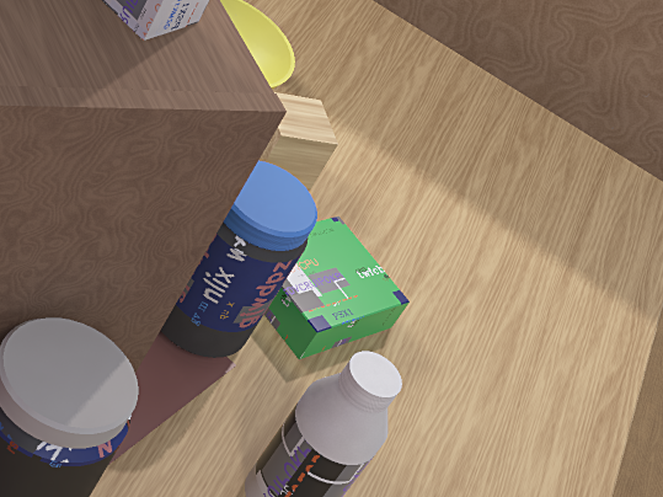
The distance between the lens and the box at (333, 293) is 979 mm.
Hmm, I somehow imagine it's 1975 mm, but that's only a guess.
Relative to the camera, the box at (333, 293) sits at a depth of 979 mm.
